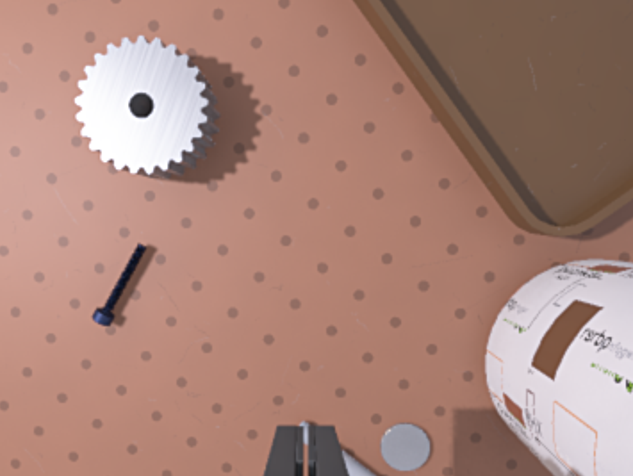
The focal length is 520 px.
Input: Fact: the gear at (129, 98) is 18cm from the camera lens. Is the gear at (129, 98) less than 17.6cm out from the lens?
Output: no
